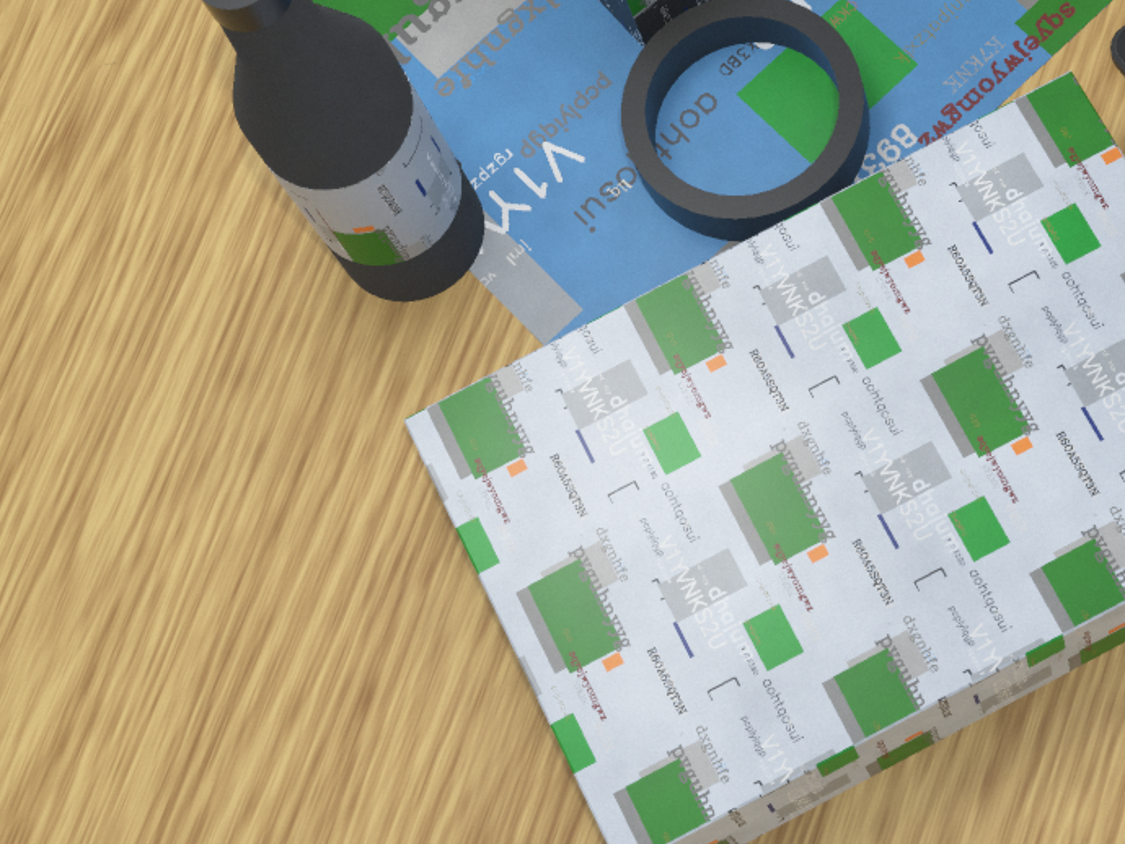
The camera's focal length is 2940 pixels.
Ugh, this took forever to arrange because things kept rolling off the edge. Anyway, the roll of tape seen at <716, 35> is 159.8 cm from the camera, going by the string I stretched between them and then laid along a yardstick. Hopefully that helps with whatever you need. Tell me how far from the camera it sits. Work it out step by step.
Distance from the camera ≈ 159.8 cm, as given
No estimate is needed, so the answer is 159.8 cm.
